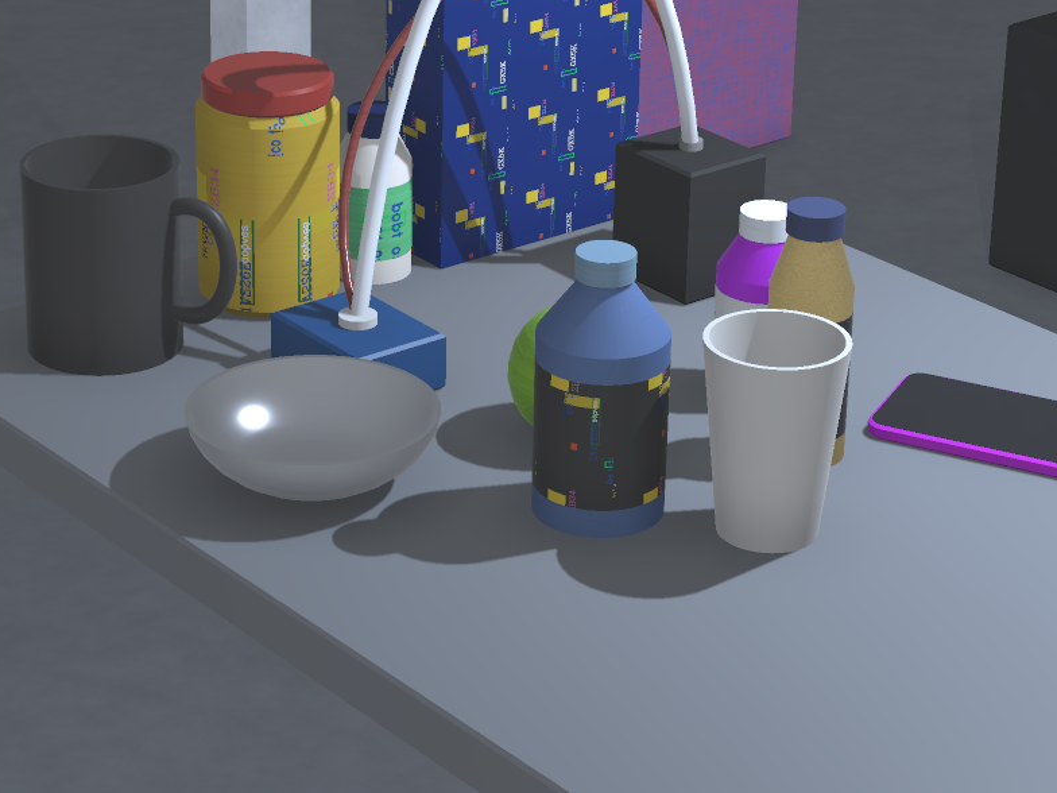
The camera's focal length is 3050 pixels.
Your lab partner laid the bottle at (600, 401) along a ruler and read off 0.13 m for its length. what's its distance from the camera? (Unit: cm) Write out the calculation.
True size = 13.0 cm (as stated)
Opposite edges: (596, 537), (607, 241)
Apparent size = sqrt((607 - 596)**2 + (537 - 241)**2) = 296 px
Distance from the camera = focal length * true size / apparent size = 3050 * 13.0 / 296 = 134.0 cm
